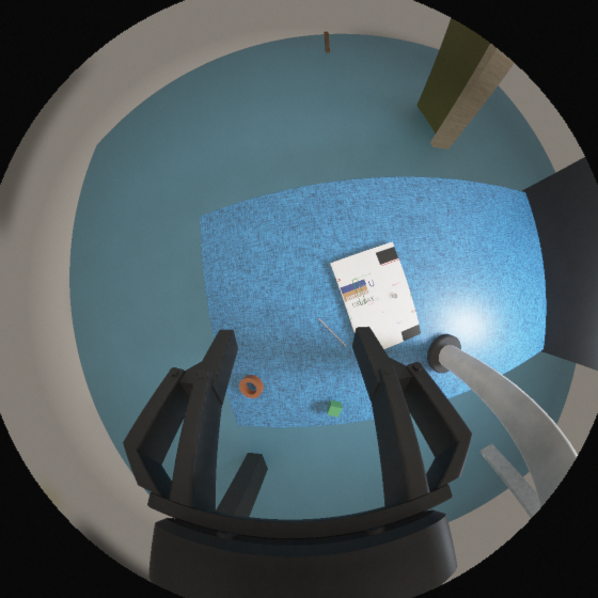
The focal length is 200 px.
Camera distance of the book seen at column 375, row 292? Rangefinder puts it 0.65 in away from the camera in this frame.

Roughly 14.5 in. The 0.65 in figure must have the wrong number or unit.

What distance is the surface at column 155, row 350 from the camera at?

Approx. 61.1 in

